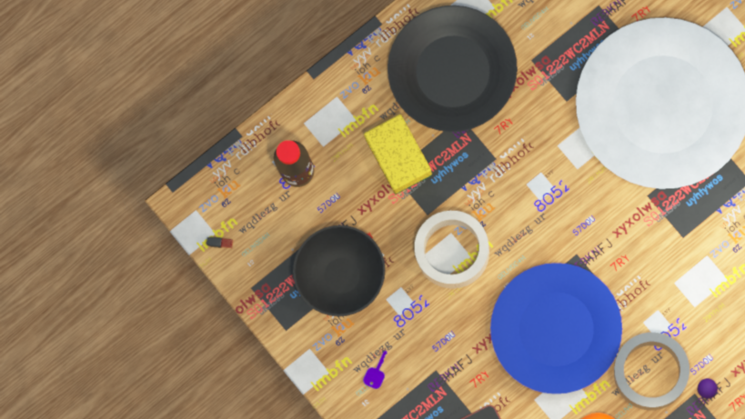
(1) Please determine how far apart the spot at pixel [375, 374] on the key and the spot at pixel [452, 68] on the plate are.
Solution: 0.44 meters
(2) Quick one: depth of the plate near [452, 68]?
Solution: 3.76 meters
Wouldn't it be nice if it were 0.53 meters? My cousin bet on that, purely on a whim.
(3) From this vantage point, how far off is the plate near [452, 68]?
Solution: 3.76 meters
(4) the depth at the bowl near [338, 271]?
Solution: 3.7 meters
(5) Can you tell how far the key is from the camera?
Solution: 3.67 meters
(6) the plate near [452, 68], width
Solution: 0.18 meters
